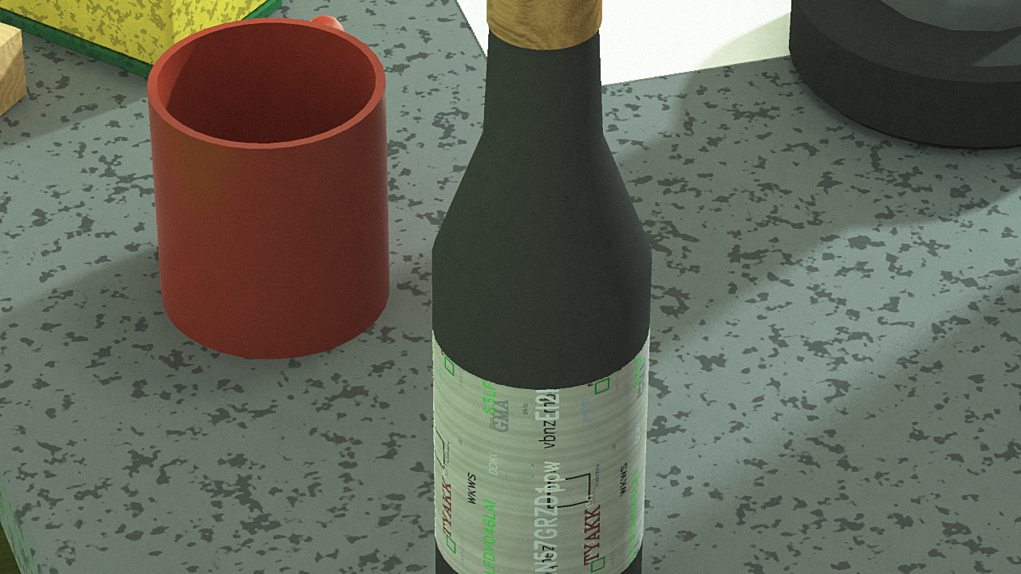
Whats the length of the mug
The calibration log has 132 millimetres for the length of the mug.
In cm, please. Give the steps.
True size ≈ 13.2 cm (from the question)
No estimate is needed, so the answer is 13.2 cm.
